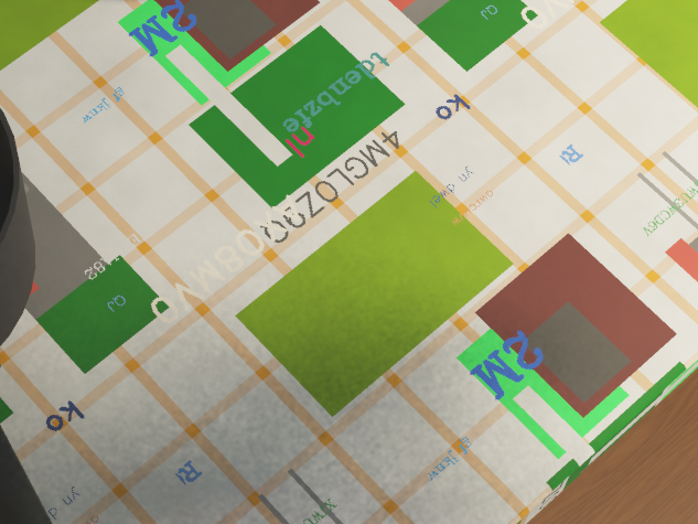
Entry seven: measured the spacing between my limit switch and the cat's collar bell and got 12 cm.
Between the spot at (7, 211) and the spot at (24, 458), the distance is 14 cm.
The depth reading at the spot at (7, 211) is 97 cm.
